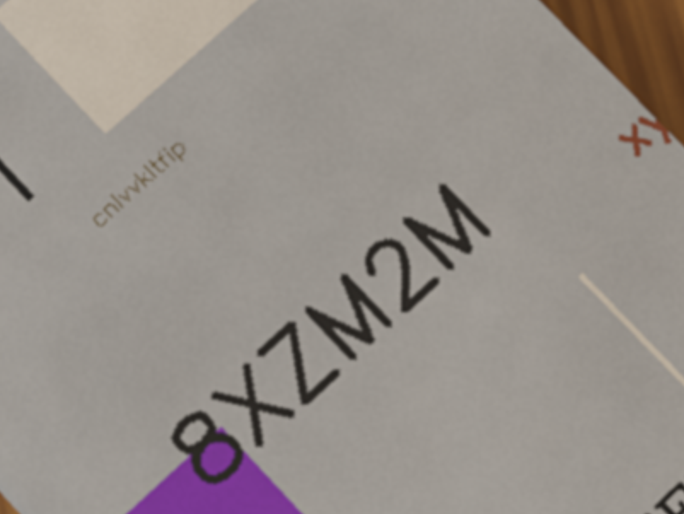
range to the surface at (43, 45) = 0.391m
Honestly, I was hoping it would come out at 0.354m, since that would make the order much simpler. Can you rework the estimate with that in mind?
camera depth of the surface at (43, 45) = 0.391m
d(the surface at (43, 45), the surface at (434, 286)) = 0.078m
